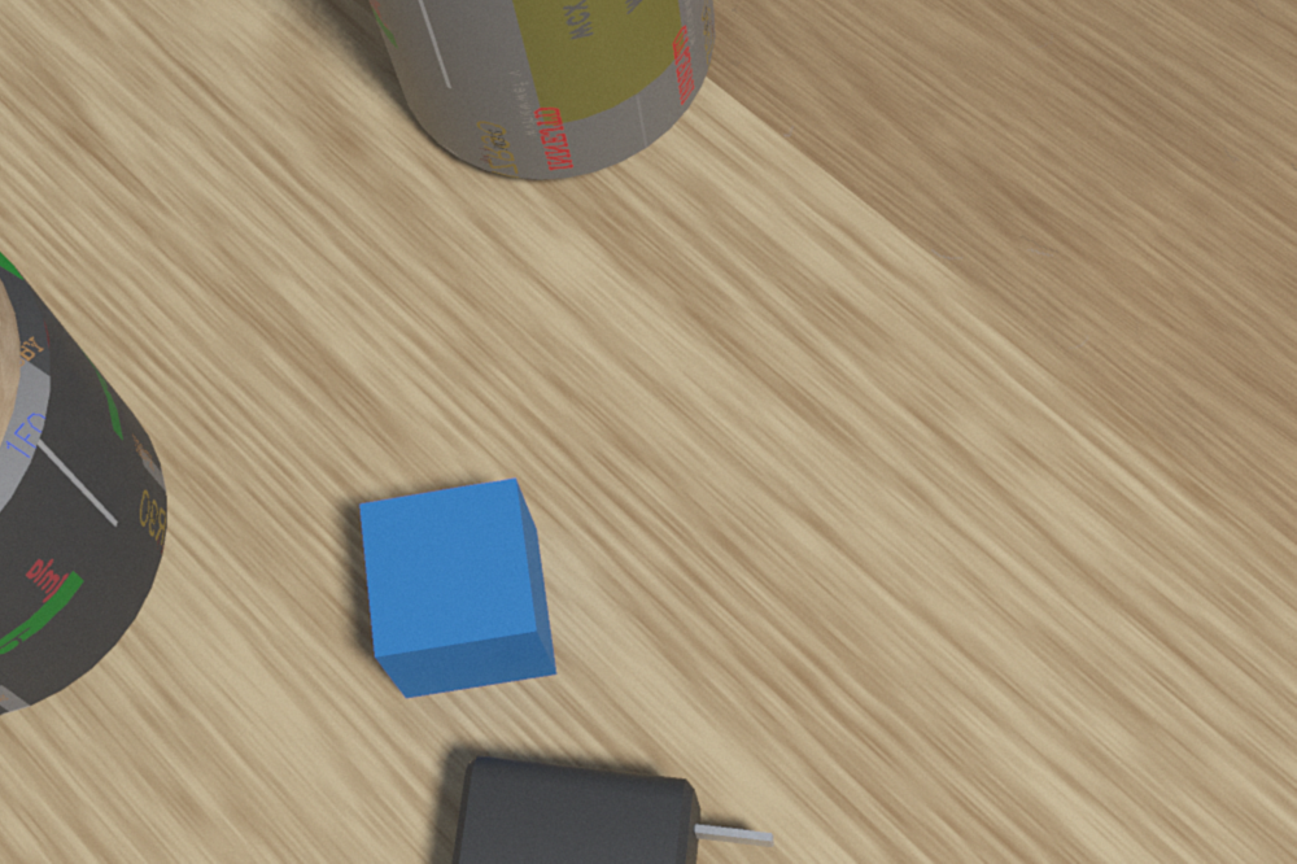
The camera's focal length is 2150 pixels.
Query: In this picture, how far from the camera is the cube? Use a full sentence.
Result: The z-distance from the camera to the cube is 427 millimeters.
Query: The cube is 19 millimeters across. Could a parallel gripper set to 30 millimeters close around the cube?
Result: yes
